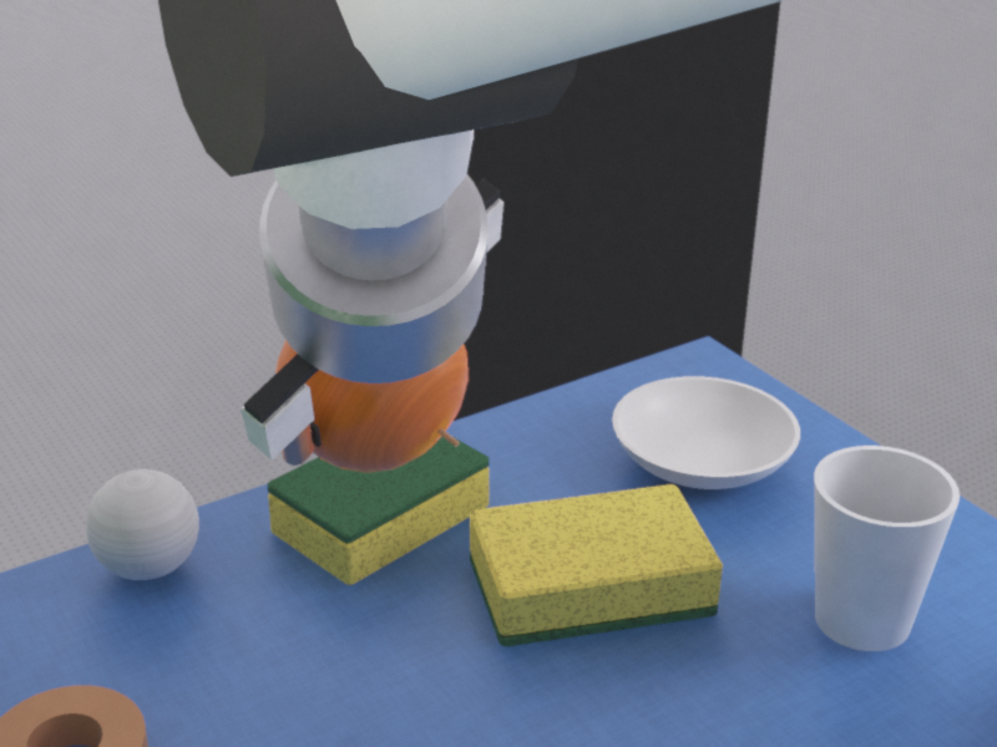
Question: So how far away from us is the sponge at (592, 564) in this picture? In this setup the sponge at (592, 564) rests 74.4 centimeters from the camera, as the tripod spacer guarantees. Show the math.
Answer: Depth ≈ 74.4 cm, as given
No estimate is needed, so the answer is 74.4 cm.
